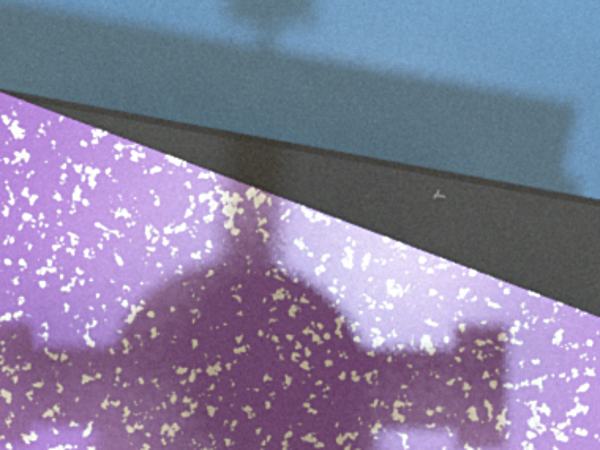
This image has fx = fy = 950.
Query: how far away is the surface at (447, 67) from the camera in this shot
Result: 1118 millimetres
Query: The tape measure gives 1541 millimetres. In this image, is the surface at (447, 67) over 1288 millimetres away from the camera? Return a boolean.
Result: true
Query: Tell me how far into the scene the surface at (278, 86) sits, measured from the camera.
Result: 1550 millimetres
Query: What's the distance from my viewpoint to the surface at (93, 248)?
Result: 349 millimetres
